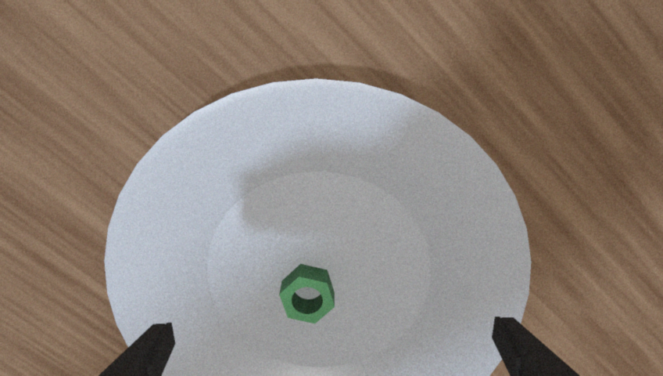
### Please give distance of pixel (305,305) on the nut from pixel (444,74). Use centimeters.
10.4

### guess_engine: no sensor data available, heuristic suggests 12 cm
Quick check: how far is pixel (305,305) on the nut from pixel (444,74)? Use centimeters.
10.4

